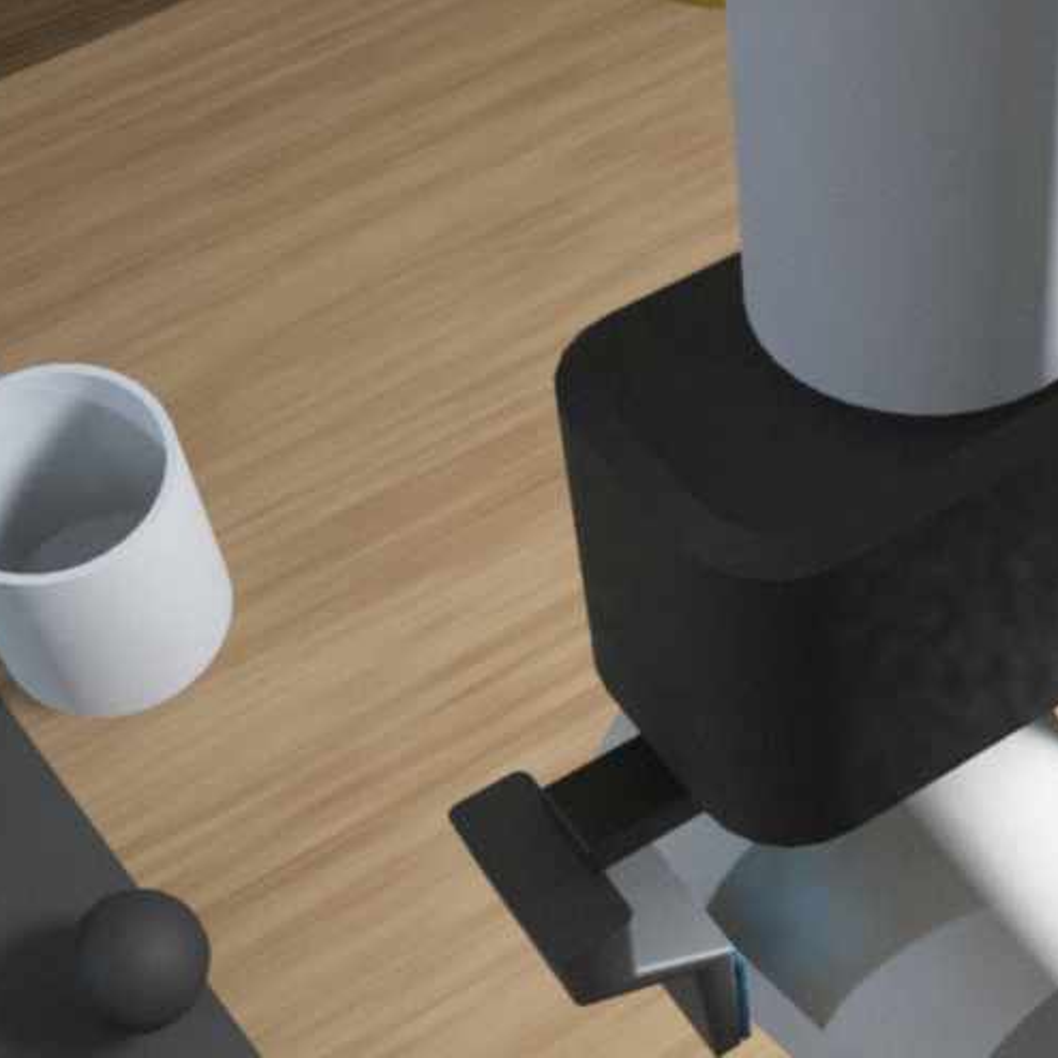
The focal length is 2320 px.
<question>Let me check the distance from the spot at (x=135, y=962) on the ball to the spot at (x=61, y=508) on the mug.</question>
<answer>Approx. 0.163 m.</answer>
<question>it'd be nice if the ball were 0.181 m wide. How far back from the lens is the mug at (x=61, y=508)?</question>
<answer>Approx. 0.728 m.</answer>
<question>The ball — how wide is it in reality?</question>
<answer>Approx. 0.038 m.</answer>
